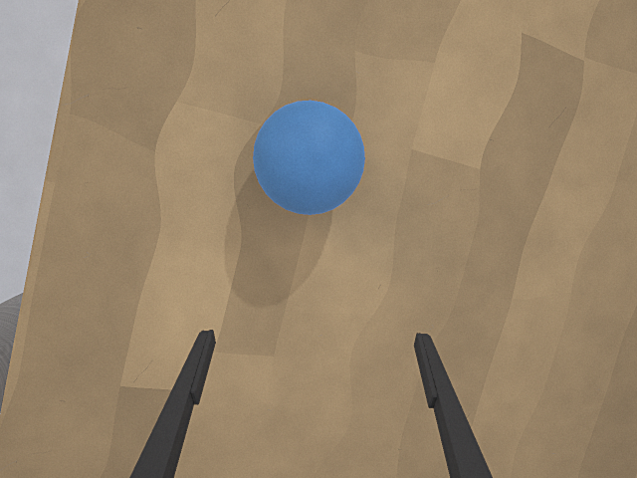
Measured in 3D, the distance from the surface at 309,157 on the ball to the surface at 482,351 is 18.4 cm.
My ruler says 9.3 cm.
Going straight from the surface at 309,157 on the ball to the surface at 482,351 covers 9.3 cm.
